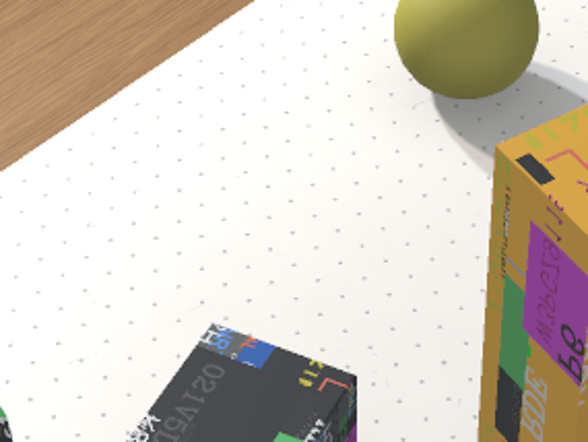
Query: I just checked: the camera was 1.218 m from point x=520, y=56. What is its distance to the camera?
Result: It's 1.218 m.
